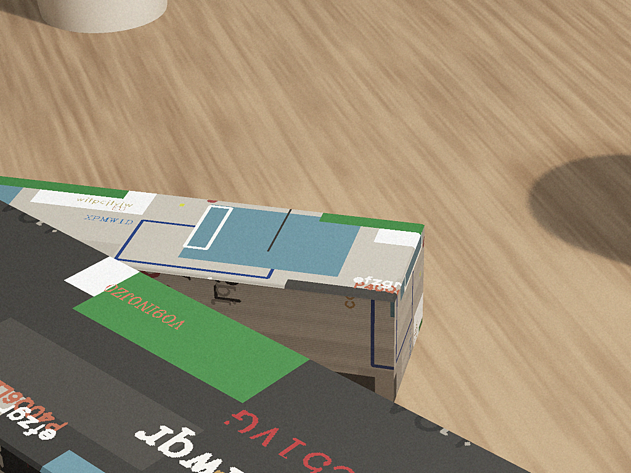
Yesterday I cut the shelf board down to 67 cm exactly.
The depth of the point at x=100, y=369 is 31.9 cm.
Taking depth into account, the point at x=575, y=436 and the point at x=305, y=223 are 10.5 cm apart.
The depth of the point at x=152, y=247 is 45.8 cm.
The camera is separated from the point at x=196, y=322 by 33.3 cm.
